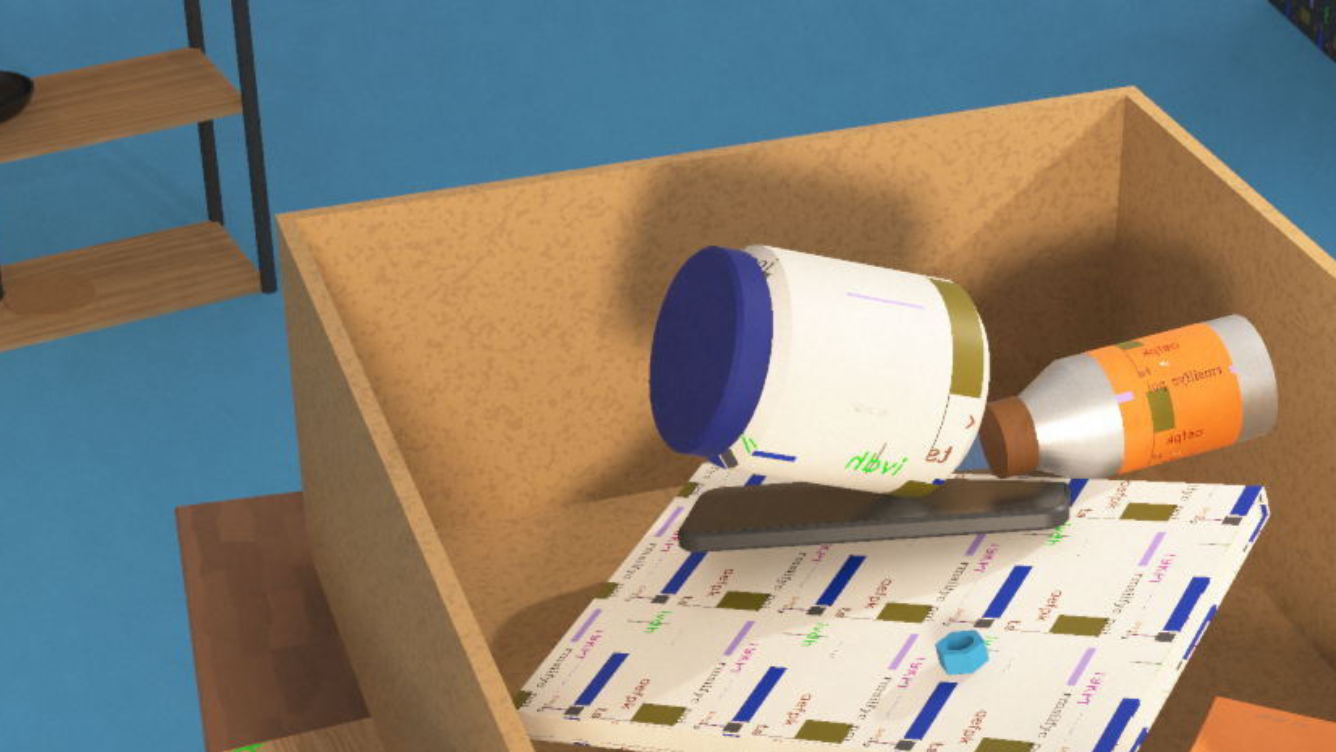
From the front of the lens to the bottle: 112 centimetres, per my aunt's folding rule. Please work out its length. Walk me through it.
Distance ≈ 112.0 cm (as stated)
Endpoints: (981, 444), (1272, 369)
Apparent size = √((1272 − 981)² + (444 − 369)²) = 301 px
Focal length ≈ 2820 px
Real size = distance × apparent size ÷ focal length = 112.0 × 301 ÷ 2820 = 12.0 cm
